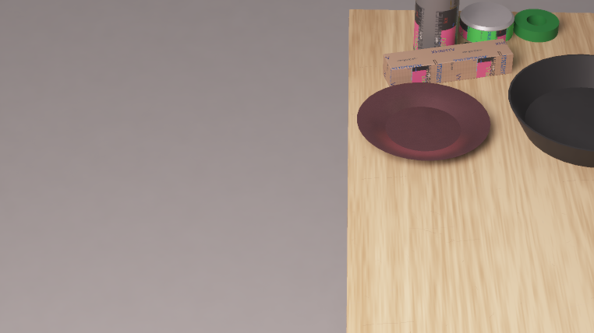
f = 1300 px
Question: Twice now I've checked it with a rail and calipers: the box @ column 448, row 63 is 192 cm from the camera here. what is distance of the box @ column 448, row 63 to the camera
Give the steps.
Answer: Depth = 192.0 cm, as given
There's nothing to calculate: the depth is 192.0 cm.
